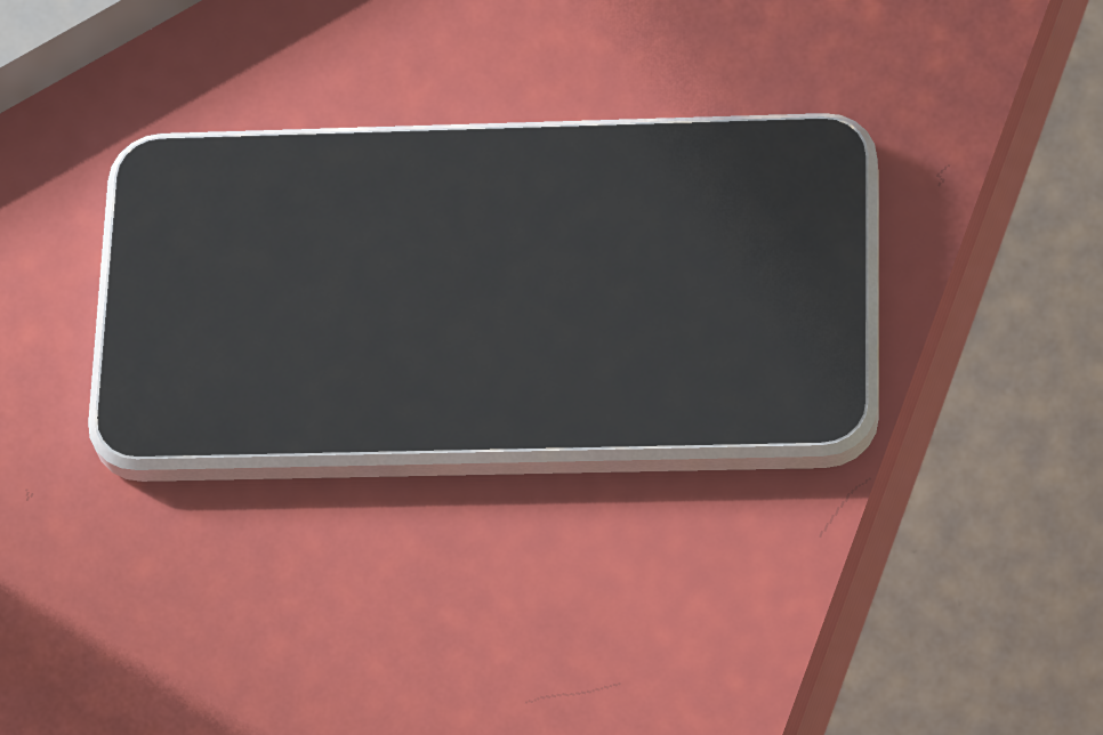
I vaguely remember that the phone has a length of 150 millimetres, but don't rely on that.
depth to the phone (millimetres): 786
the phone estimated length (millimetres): 142
